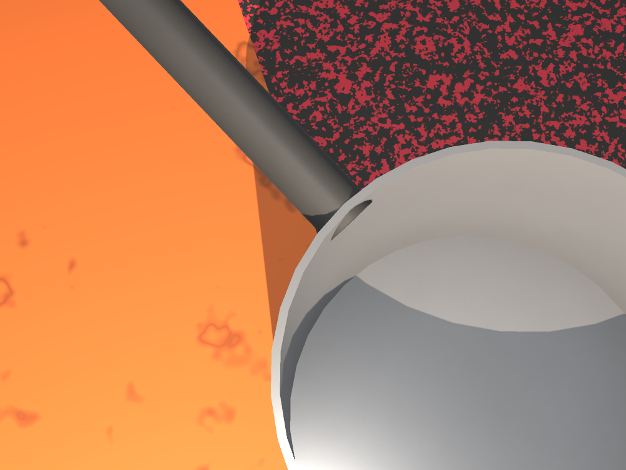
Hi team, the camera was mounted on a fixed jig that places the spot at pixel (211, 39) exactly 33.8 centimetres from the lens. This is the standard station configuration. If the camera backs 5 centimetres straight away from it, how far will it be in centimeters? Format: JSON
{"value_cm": 38.8}
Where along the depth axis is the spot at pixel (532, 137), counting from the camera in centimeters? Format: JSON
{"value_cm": 43.9}
